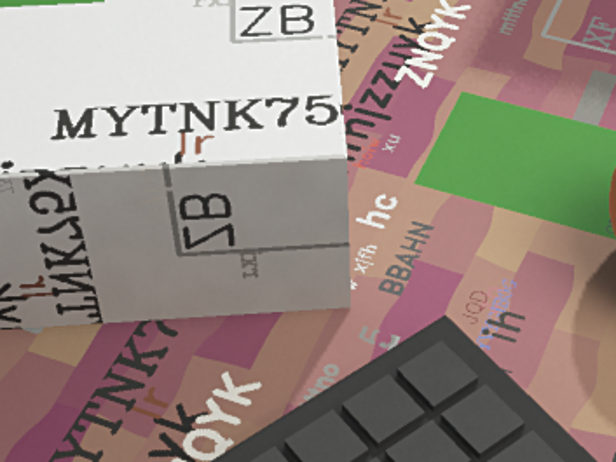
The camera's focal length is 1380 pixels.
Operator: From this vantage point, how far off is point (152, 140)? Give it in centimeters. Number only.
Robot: 38
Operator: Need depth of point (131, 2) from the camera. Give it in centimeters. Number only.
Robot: 42.2
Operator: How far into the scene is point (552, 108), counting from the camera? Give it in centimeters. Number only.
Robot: 47.8
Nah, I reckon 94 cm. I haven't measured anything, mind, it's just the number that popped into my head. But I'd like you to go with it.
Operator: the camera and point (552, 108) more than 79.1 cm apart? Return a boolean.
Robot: false
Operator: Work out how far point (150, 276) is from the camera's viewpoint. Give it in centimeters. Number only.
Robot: 40.6
